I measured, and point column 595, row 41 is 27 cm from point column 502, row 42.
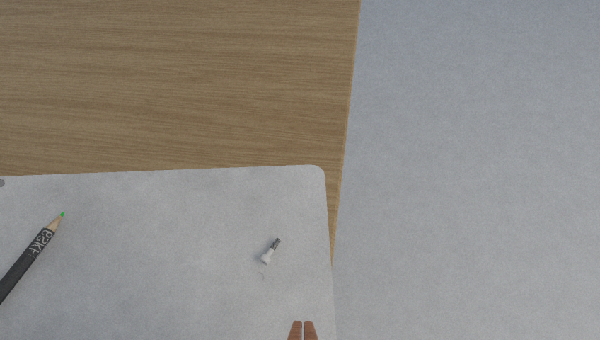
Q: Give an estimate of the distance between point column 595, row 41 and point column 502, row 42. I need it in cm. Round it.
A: 27 cm.
